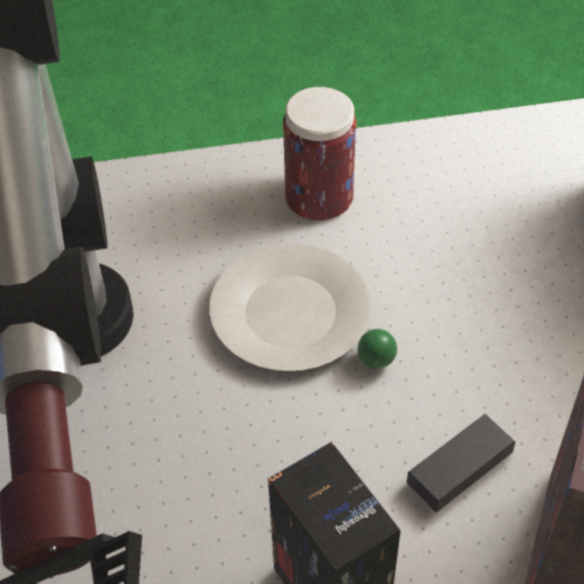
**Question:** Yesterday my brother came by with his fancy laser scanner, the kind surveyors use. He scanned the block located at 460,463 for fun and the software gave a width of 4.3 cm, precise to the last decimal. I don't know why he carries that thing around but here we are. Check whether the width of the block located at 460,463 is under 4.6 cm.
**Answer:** Yes.

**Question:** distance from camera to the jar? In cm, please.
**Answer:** 110.6 cm.

